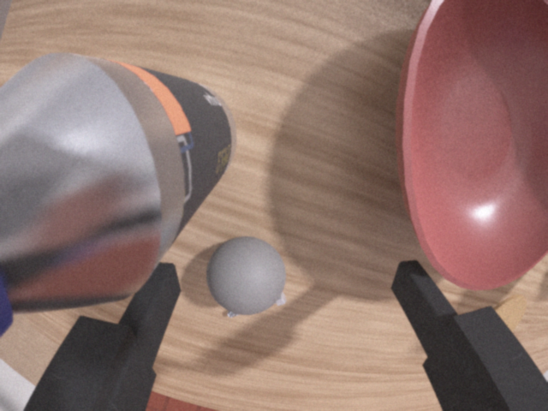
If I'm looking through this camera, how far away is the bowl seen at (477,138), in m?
0.111
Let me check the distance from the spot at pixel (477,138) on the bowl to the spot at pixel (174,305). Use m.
0.182
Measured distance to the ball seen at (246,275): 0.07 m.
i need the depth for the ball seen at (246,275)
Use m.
0.07
